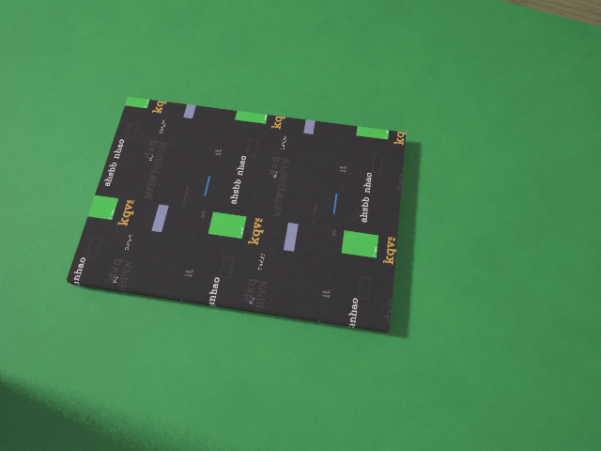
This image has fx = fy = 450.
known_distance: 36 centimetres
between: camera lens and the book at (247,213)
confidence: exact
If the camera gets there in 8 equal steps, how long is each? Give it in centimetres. 4.5 centimetres
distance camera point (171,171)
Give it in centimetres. ~37.3 centimetres
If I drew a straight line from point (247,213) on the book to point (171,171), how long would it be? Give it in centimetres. ~7.4 centimetres
